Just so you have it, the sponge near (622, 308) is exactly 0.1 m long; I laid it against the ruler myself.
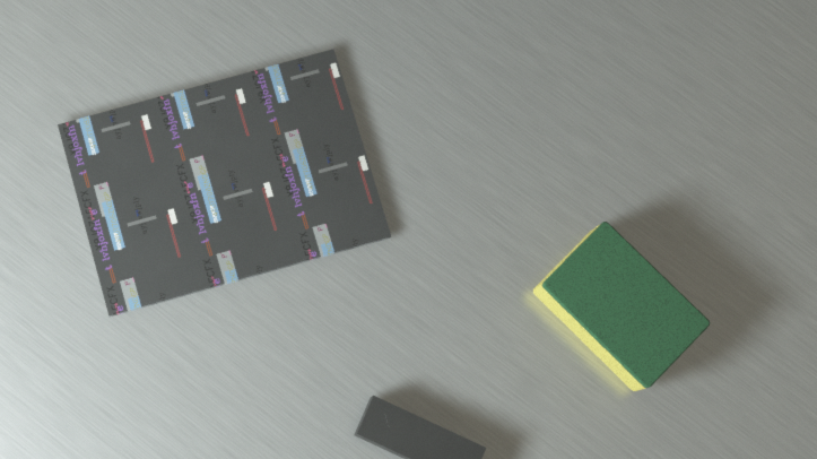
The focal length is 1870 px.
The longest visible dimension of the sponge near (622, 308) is 0.1 m.
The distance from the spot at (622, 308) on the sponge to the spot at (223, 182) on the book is 0.3 m.
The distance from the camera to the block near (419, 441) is 1.3 m.
